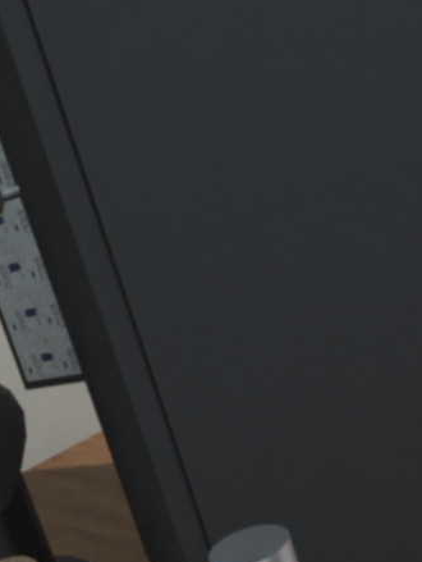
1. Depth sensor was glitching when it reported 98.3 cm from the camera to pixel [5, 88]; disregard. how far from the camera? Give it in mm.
607 millimetres.
